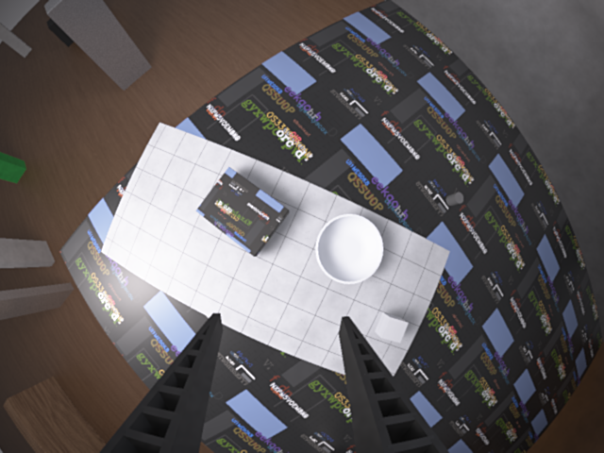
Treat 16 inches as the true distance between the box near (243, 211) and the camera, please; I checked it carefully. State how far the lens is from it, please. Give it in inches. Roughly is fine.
Based on your figure, 16 inches.
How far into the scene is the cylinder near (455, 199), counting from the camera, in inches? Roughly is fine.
The camera is 17 inches from the cylinder near (455, 199).
